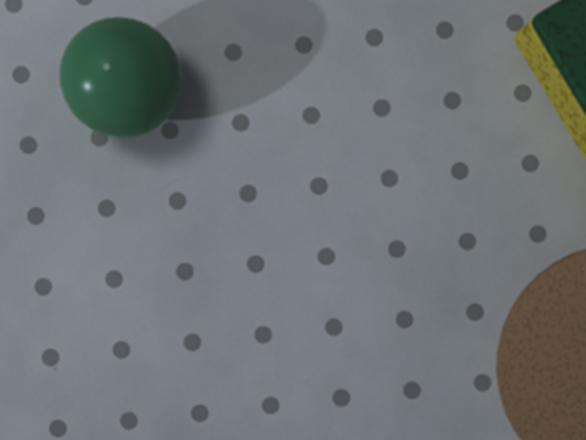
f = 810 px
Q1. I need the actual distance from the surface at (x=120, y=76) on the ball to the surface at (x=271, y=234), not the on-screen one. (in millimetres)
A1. About 84 mm apart.

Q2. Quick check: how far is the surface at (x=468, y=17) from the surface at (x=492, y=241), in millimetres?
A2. It's about 88 mm.

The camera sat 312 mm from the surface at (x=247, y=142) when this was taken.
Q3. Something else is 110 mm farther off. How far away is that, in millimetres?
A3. It works out to 422 mm.

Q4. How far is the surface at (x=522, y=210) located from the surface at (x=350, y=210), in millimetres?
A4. 66 mm

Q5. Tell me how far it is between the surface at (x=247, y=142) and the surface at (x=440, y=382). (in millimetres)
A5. I get 119 mm.

